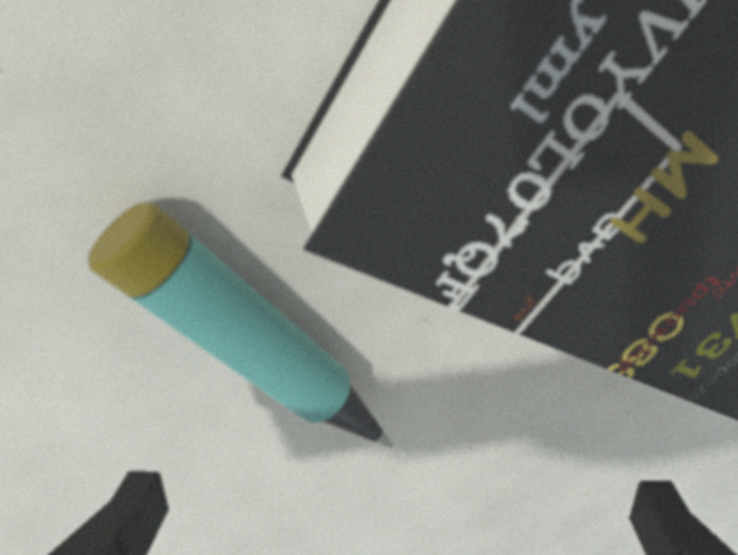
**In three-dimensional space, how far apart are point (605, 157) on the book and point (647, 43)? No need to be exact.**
0.02 m

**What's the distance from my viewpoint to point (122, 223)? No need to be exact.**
0.11 m

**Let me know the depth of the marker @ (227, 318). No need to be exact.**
0.12 m

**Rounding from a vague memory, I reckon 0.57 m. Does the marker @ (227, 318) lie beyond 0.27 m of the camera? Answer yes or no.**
no

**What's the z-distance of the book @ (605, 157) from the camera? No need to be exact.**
0.1 m

